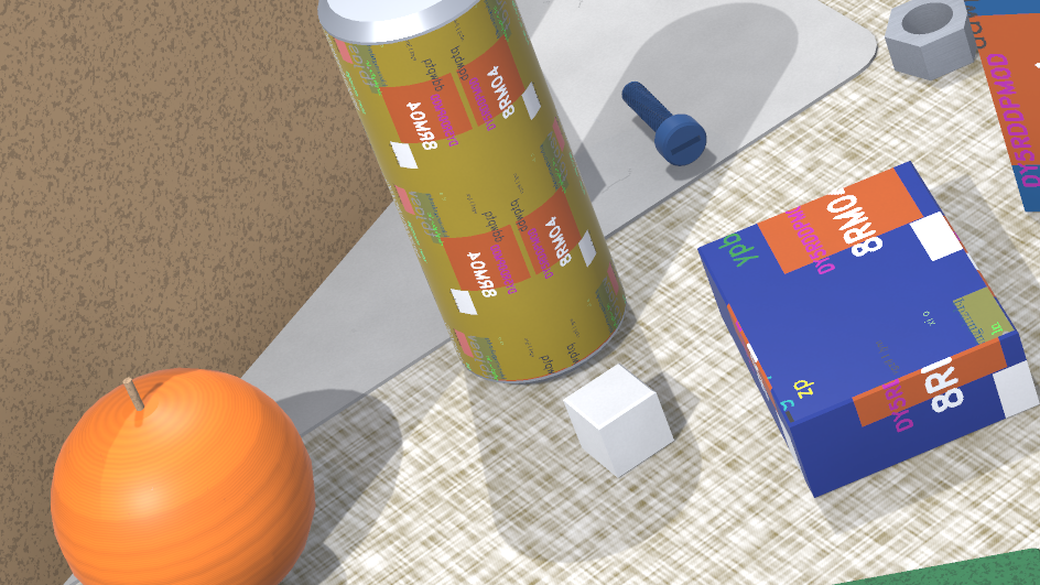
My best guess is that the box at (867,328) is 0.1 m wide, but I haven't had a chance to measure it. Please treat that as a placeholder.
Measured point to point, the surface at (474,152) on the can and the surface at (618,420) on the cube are 0.085 m apart.
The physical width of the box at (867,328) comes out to 0.07 m.
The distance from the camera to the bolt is 1.158 m.
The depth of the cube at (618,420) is 1.049 m.
